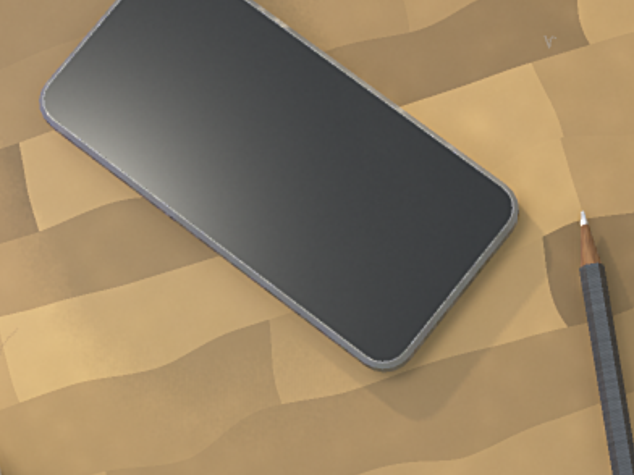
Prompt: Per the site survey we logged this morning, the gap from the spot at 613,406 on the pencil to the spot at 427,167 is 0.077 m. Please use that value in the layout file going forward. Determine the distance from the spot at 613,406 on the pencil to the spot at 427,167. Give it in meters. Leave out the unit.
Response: 0.077

